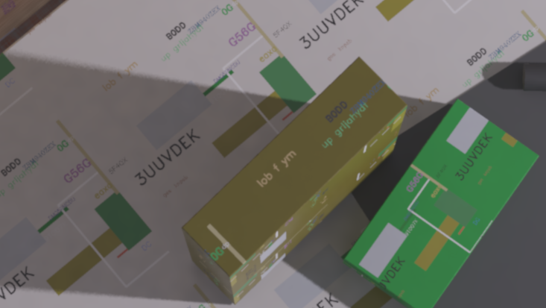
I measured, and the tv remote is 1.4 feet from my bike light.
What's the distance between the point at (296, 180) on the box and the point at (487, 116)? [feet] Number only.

1.2

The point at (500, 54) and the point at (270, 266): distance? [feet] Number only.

1

